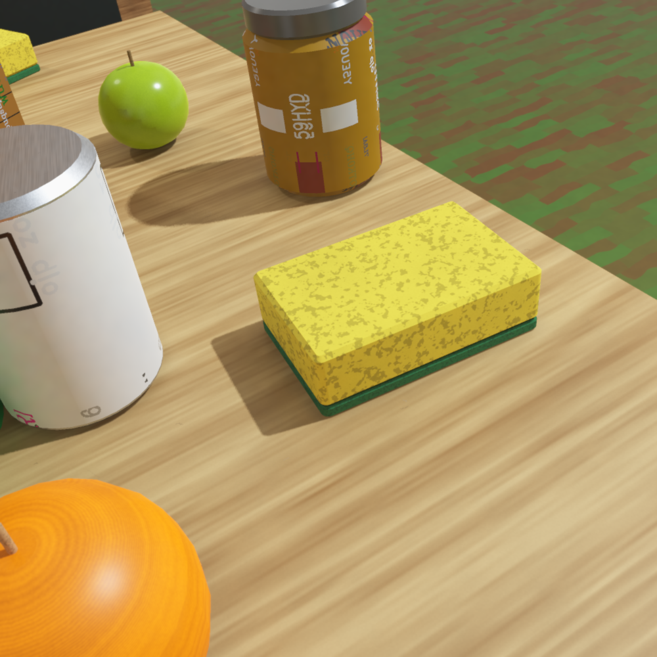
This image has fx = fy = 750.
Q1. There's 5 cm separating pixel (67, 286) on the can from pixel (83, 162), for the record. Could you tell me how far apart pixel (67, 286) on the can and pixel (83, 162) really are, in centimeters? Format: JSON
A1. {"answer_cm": 5}

